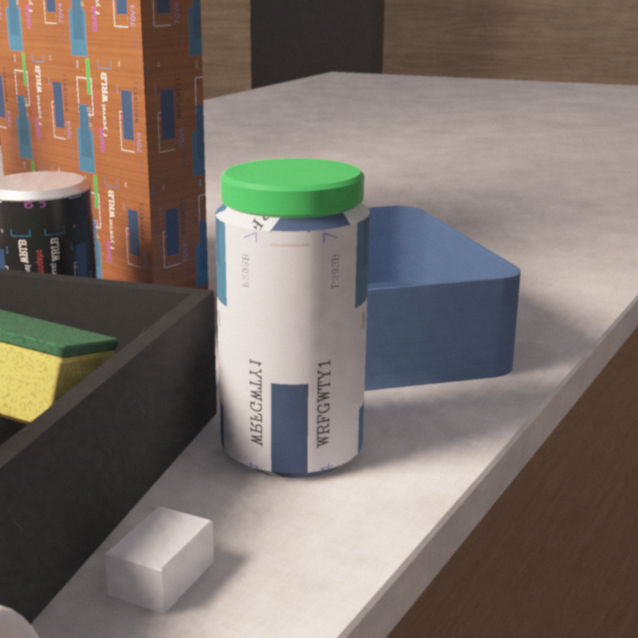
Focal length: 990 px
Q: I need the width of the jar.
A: That'd be about 7 cm.
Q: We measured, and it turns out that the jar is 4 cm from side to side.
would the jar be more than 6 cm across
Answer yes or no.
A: No
